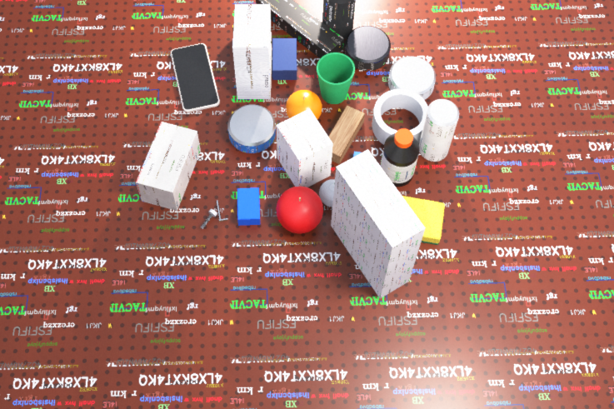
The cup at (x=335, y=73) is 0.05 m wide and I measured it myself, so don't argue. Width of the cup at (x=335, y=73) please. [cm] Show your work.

Real size = 5.0 cm (your figure)
No estimate is needed, so the answer is 5.0 cm.
